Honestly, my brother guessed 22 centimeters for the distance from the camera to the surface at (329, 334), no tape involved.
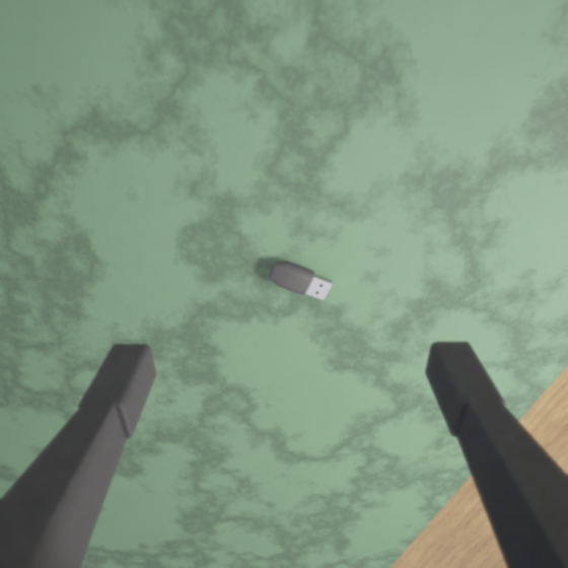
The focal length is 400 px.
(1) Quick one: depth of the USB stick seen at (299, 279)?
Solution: 22.2 centimeters.
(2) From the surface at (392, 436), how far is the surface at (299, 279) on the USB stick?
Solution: 16.4 centimeters.
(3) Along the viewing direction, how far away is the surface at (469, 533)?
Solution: 157.4 centimeters.
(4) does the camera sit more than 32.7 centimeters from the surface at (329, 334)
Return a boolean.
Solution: False
